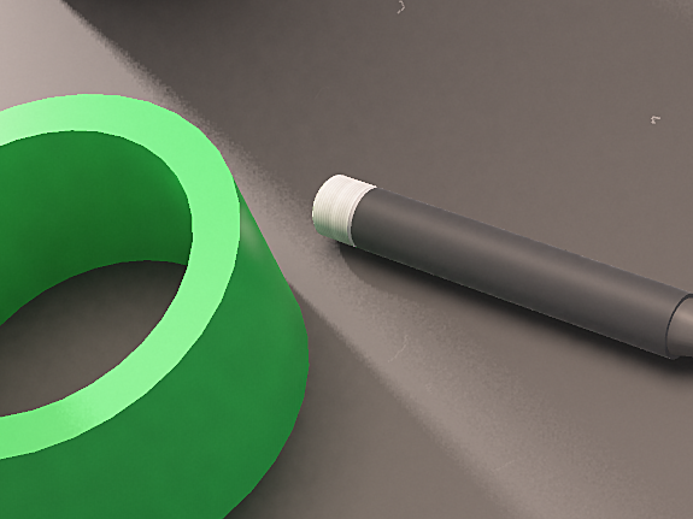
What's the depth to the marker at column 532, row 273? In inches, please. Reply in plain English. Measured from the camera, the marker at column 532, row 273 is 20.5 inches away.
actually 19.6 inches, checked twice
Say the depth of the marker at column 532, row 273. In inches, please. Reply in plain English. The z-distance from the camera to the marker at column 532, row 273 is 19.6 inches.
